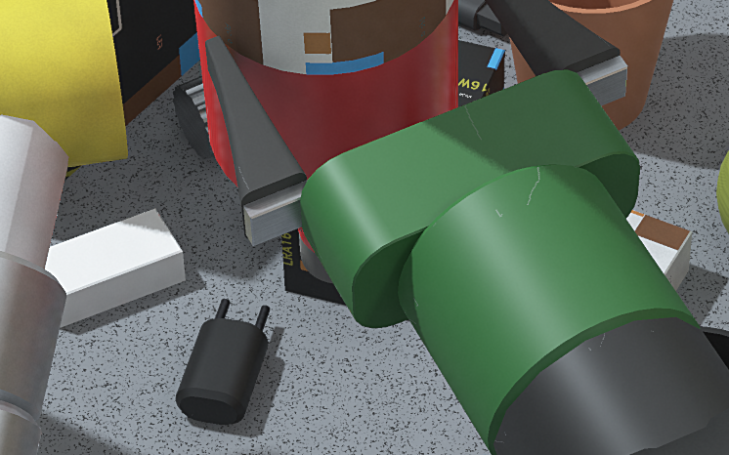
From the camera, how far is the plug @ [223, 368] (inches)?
about 48.9 inches
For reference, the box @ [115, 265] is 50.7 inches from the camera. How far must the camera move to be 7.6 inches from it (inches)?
43.1 inches
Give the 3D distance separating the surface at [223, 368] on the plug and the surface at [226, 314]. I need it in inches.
about 2.2 inches
